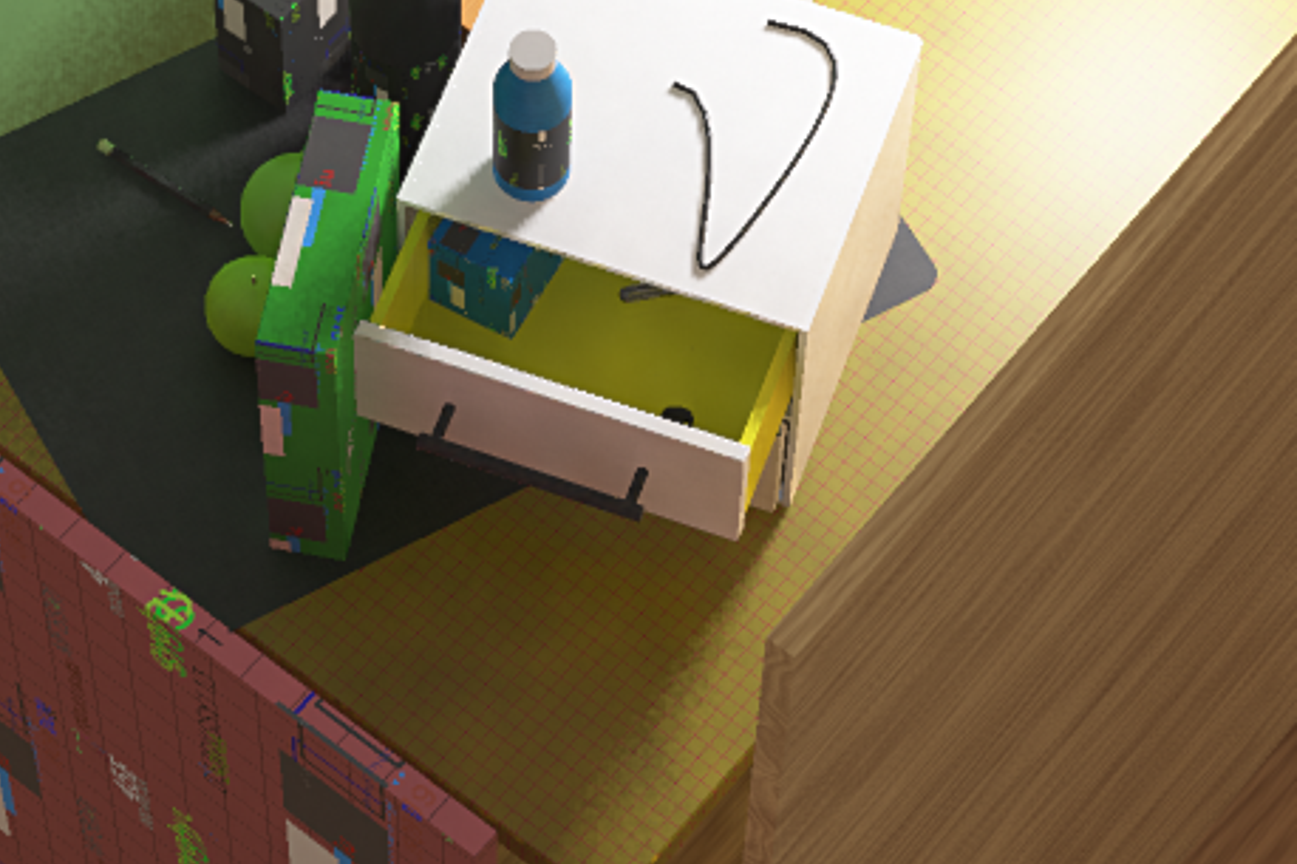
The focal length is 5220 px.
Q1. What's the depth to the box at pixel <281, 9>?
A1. 3.57 metres.

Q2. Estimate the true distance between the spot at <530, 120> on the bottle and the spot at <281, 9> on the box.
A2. 0.36 metres.

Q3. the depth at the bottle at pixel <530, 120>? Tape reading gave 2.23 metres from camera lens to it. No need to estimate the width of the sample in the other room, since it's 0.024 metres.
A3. 2.23 metres.

